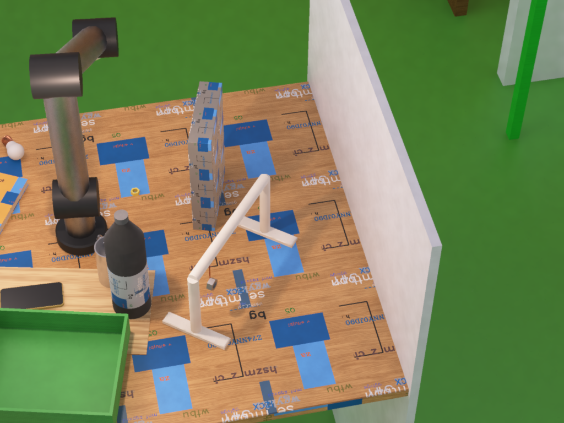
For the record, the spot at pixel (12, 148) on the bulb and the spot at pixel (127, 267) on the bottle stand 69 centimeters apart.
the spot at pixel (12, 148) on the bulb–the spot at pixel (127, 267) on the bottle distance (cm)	69
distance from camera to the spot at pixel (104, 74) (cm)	550
